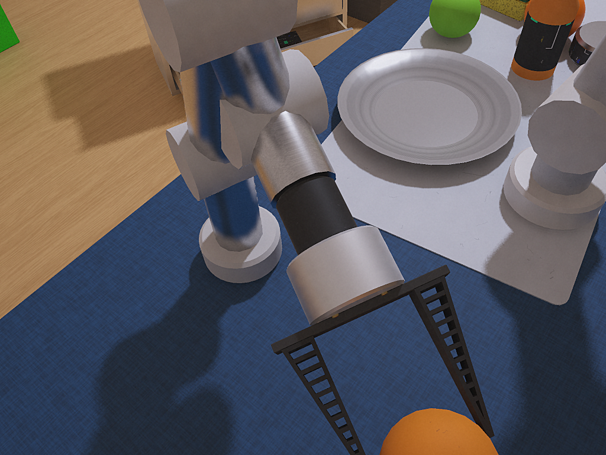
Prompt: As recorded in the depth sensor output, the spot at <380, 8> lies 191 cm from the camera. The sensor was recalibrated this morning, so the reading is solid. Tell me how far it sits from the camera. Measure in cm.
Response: 191 centimeters.

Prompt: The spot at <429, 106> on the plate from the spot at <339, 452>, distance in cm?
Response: 45.5 centimeters.

